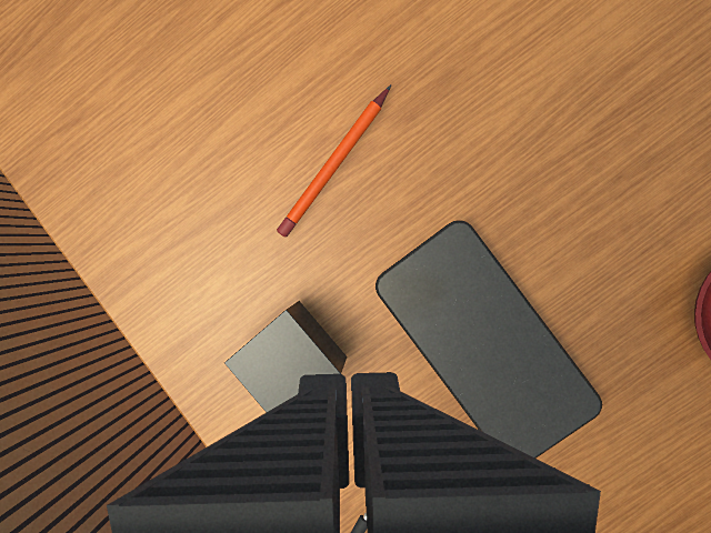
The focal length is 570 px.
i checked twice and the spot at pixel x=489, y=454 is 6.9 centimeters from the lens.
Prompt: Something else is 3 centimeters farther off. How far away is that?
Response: 9.9 centimeters

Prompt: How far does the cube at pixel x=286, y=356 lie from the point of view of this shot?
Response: 25.8 centimeters

